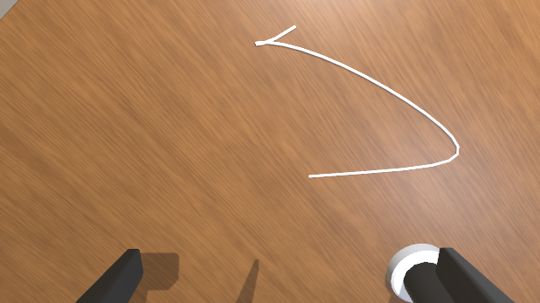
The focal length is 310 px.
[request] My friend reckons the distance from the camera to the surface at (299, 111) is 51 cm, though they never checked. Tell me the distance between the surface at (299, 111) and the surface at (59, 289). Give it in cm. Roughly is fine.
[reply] 43
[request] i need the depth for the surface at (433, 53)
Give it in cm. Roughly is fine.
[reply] 37
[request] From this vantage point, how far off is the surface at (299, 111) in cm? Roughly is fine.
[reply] 39
